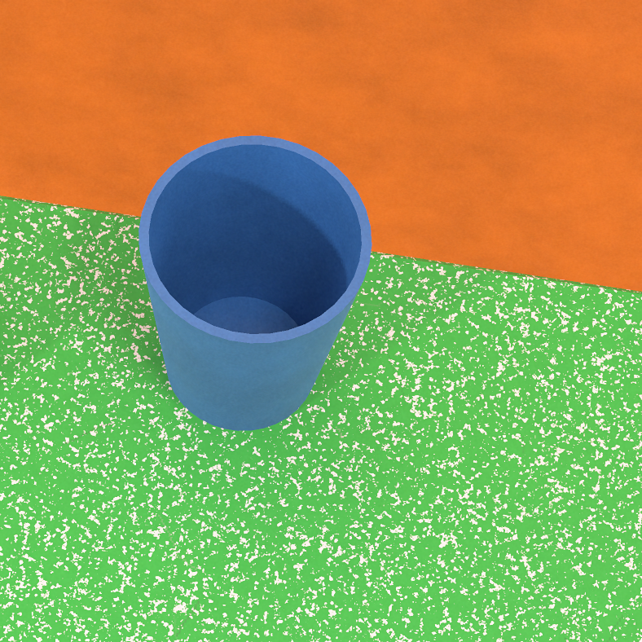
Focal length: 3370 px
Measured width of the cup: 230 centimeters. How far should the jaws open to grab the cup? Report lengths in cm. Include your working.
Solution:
230 centimeters can't be right, so I'll go by the picture.
Distance from the camera ≈ 99.3 cm
Edge pixels: (151, 304), (370, 255)
Apparent size = √((370 - 151)² + (304 - 255)²) = 224 px
True size = distance from the camera × apparent size / focal length = 99.3 × 224 / 3370 = 6.6 cm
